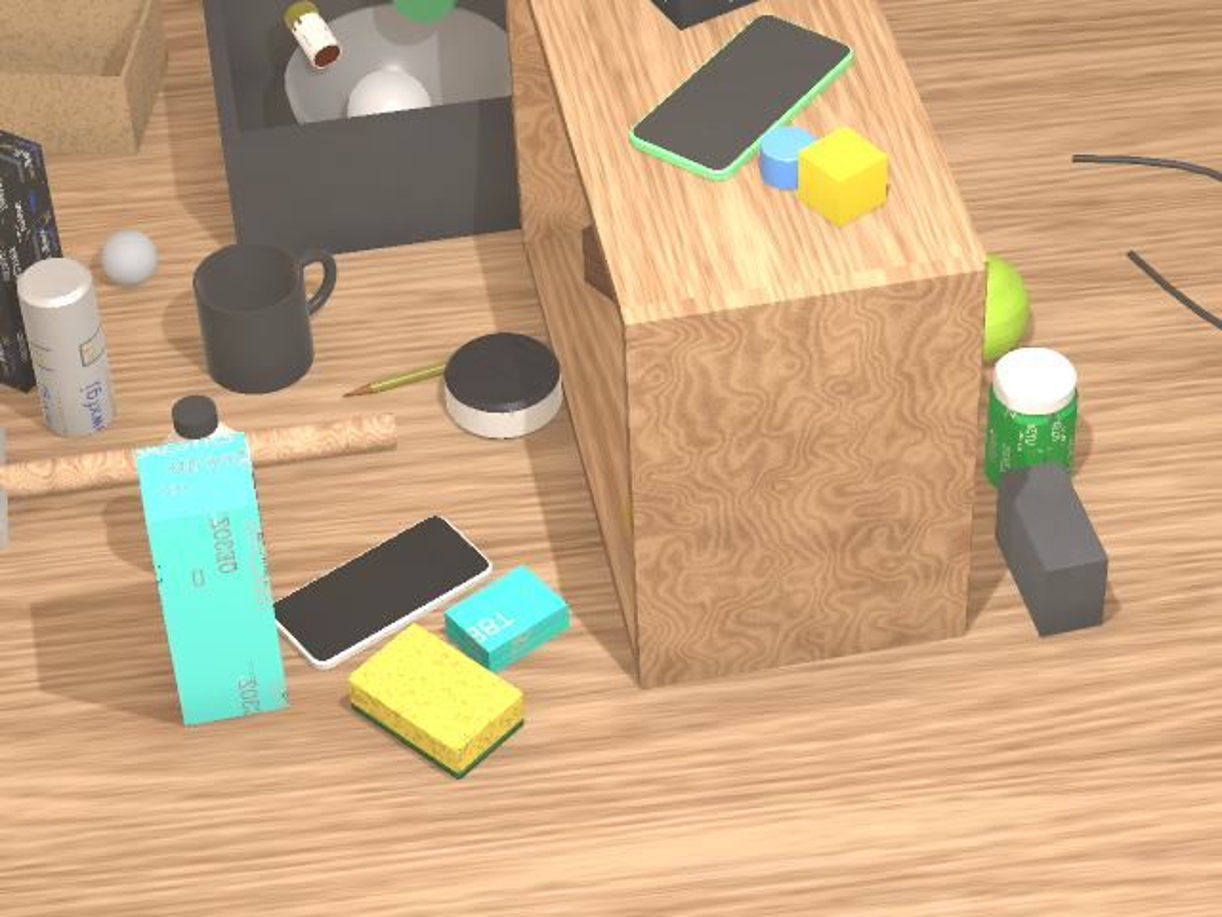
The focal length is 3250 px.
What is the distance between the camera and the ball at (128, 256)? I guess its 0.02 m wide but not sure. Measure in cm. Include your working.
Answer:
Real size ≈ 4.0 cm
Edge pixels: (102, 256), (155, 256)
Size in pixels = 155 − 102 = 53 px
Distance = focal length × real size / size in pixels = 3250 × 4.0 / 53 = 245.3 cm
